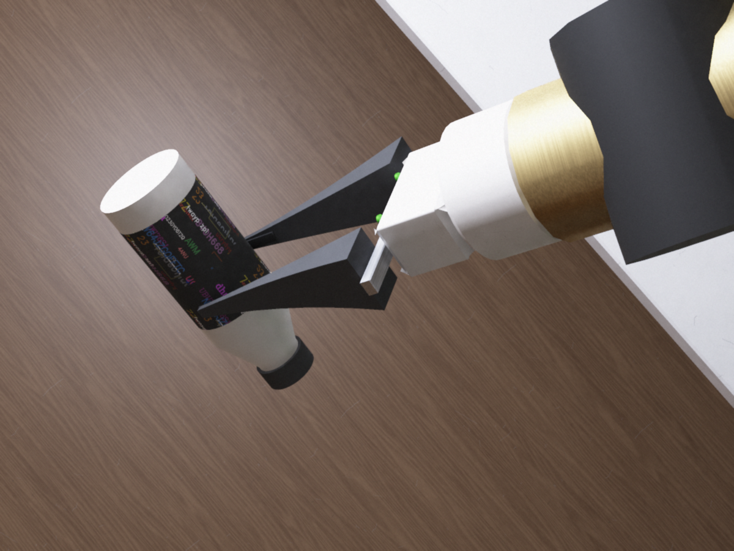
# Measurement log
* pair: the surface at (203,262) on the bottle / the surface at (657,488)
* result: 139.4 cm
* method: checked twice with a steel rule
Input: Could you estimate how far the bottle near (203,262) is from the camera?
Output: 89.8 cm
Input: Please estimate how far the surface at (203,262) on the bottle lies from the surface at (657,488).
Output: 139.4 cm
